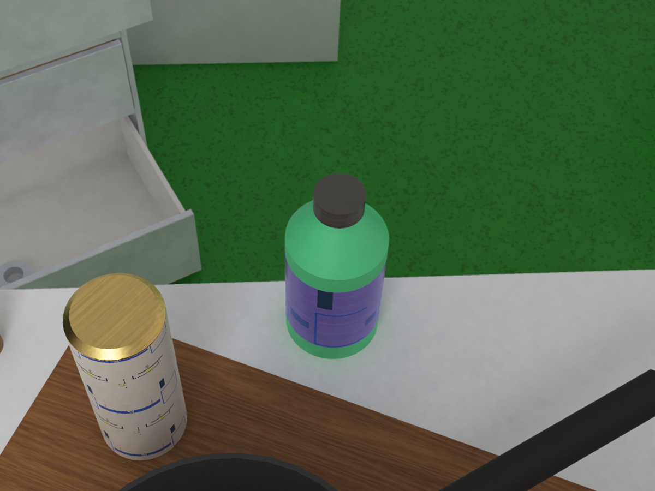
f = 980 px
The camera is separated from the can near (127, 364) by 49.8 centimetres.
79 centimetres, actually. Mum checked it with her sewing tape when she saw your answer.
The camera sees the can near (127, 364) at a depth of 79 centimetres.
